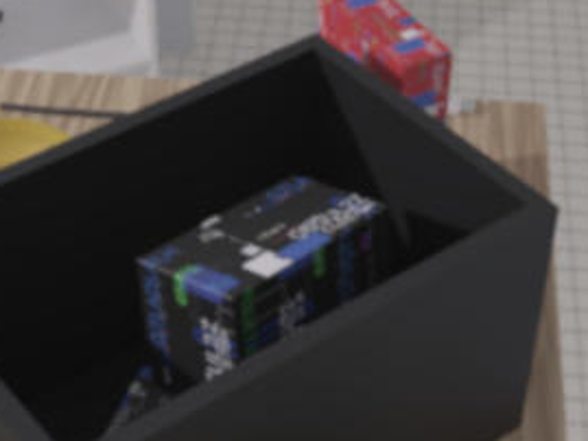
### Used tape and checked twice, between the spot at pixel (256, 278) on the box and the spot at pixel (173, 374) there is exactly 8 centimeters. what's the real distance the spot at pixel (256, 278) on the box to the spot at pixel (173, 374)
It comes to 8 centimeters.

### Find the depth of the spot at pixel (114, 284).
87 centimeters.

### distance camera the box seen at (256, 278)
The depth is 73 centimeters.

